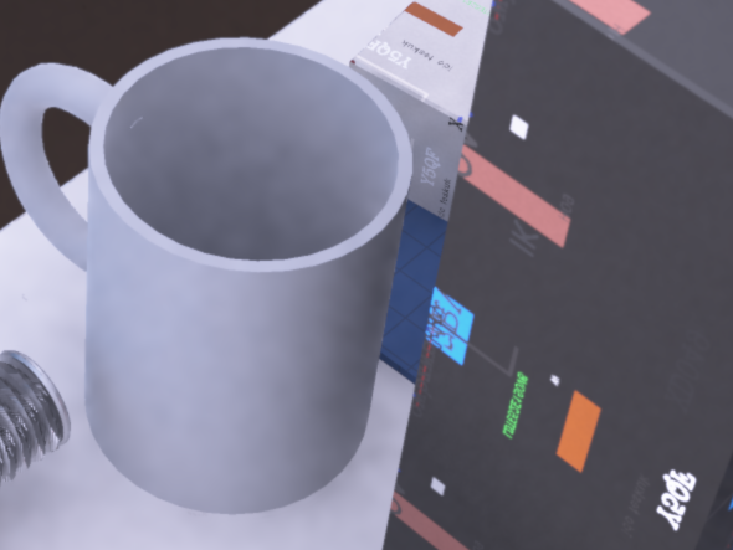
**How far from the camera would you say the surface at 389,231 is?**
About 46.7 centimeters.

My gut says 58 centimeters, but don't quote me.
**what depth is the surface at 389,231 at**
About 46.7 centimeters.

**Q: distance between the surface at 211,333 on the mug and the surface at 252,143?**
About 6.7 centimeters.

